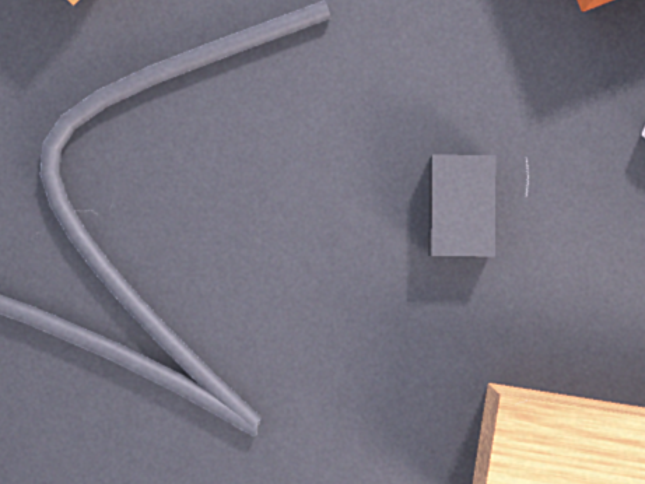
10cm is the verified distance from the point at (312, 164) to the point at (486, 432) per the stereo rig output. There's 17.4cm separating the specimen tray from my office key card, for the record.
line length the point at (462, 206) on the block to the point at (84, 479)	14.8cm
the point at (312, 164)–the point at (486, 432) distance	10cm
